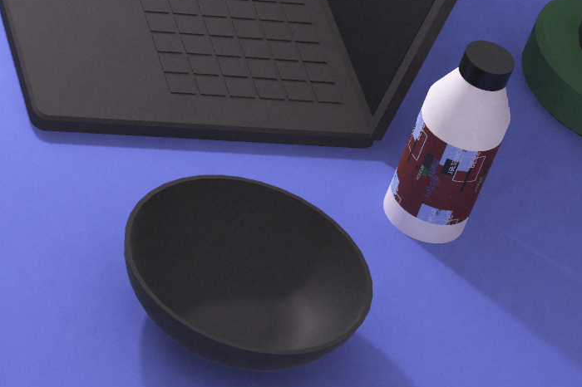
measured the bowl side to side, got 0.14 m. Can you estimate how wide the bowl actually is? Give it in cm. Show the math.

True size = 14.0 cm (from the question)
Answer: 14.0 cm
